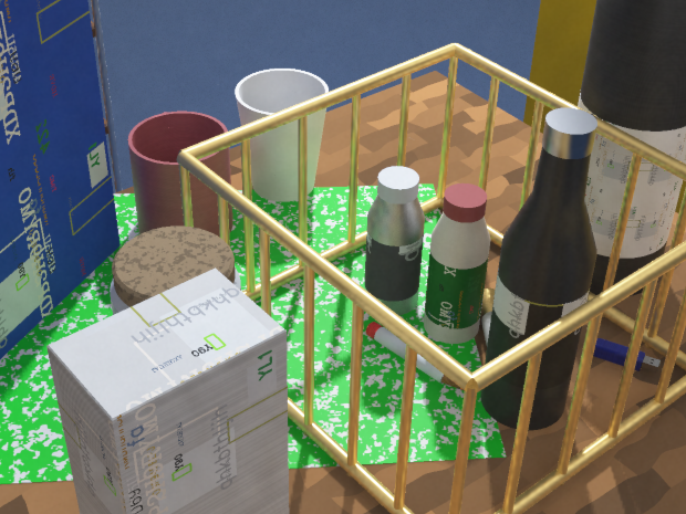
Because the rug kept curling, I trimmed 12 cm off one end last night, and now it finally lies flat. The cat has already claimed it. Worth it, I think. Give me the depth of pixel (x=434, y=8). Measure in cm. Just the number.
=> 288
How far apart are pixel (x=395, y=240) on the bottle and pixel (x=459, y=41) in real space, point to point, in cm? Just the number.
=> 202
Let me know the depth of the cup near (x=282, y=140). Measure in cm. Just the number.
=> 91
